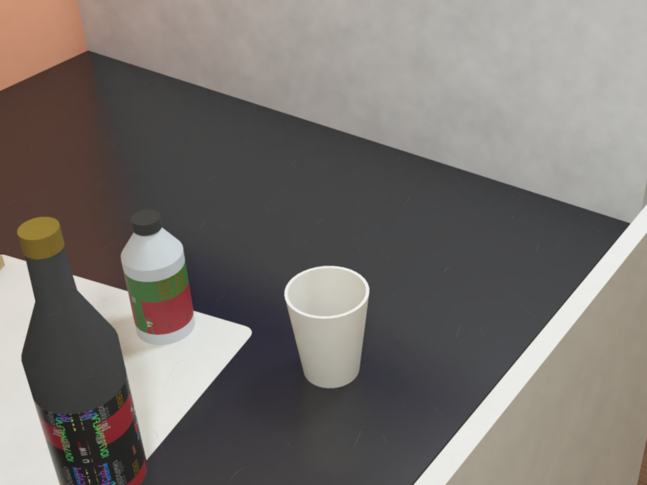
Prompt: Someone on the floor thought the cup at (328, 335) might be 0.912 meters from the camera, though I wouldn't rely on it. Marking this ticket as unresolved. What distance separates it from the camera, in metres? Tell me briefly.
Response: 0.926 meters, roughly.

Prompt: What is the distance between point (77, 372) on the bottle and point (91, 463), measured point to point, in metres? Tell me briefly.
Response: About 0.098 meters apart.

